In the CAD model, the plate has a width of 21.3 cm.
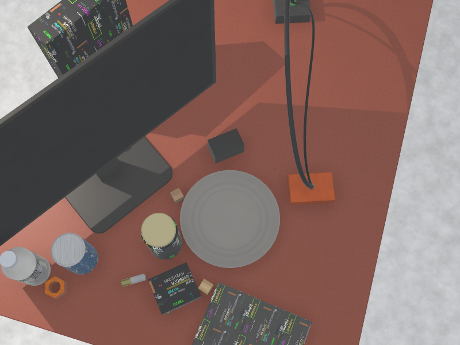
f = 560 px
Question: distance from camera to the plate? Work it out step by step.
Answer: Real span = 21.3 cm (your figure)
Opposite edges: (180, 219), (279, 219)
Apparent span = 279 - 180 = 99 px
Depth = focal length * real span / apparent span = 560 * 21.3 / 99 = 120.5 cm
